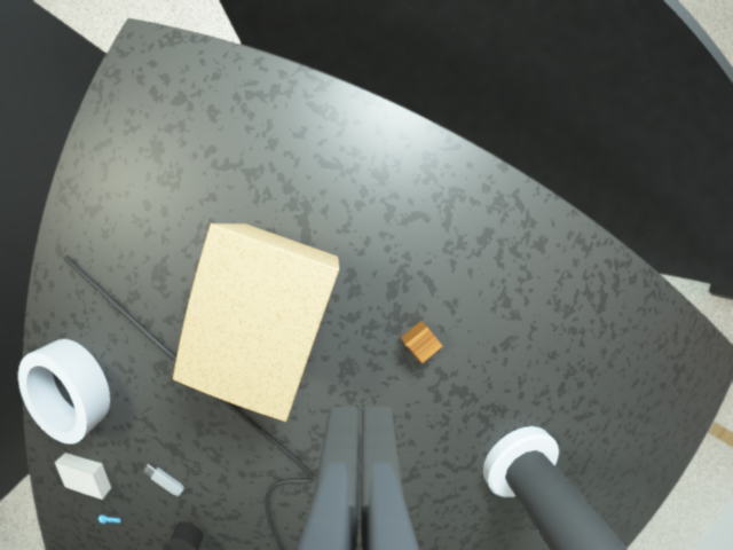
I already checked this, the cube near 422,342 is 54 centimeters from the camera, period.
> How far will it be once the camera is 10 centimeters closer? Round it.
44 centimeters
